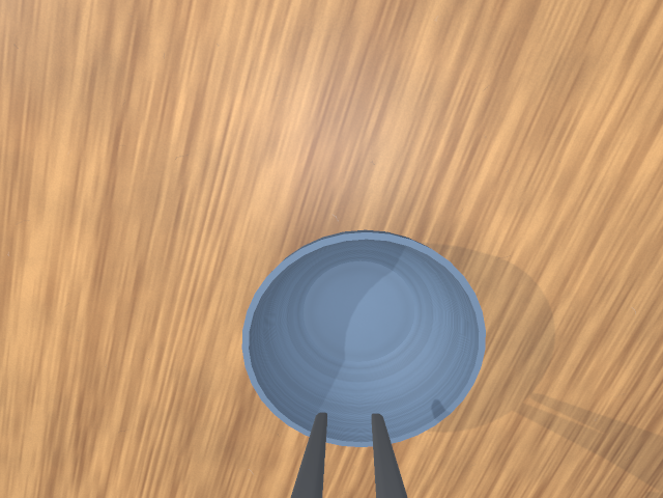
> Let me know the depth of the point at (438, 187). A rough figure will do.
About 9 in from the camera.
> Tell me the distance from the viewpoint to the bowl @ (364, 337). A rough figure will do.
About 9 in.
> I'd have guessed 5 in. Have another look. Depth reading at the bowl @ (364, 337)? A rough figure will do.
Depth: 9 in.
